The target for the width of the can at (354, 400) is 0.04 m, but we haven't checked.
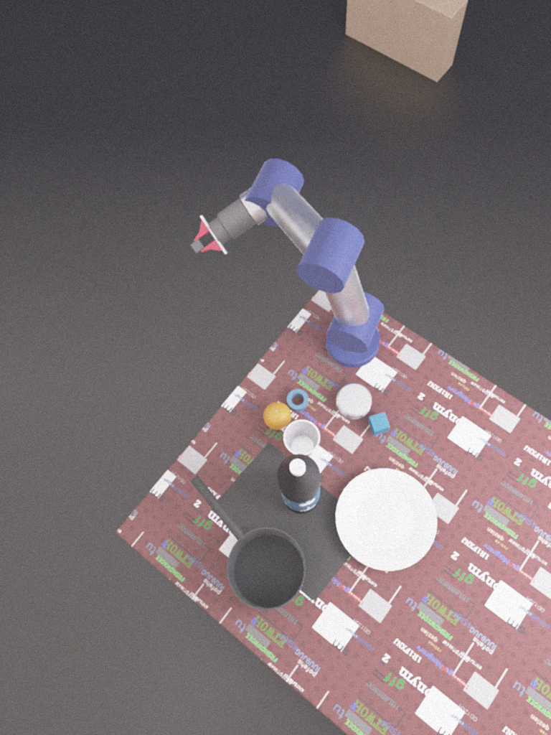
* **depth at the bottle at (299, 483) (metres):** 1.28
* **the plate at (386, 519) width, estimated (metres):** 0.23
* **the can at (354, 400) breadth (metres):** 0.08
